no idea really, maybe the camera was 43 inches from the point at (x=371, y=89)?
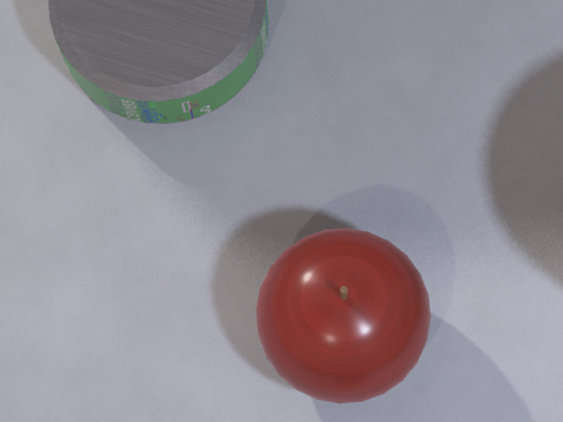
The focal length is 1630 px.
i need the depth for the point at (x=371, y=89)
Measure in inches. 25.7 inches.
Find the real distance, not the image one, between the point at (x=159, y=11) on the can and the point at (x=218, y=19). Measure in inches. The distance is about 0.9 inches.
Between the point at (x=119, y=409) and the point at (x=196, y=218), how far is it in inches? That's roughly 3.1 inches.
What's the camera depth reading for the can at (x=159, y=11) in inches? Close to 24.7 inches.
